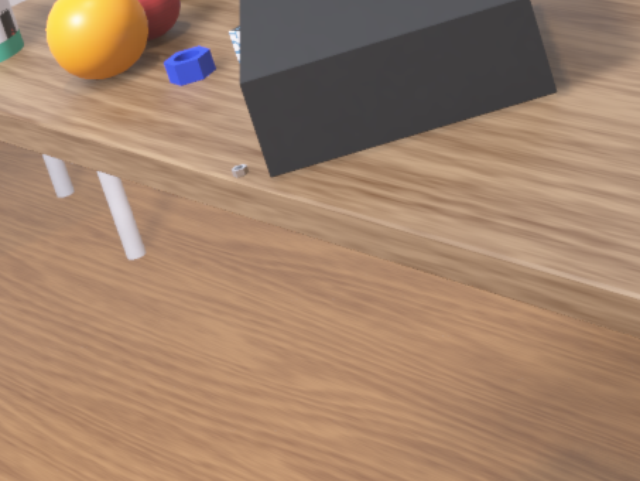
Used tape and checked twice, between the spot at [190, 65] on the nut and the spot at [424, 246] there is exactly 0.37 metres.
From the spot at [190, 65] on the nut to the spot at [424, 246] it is 0.37 metres.
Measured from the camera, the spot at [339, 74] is 1.47 metres away.
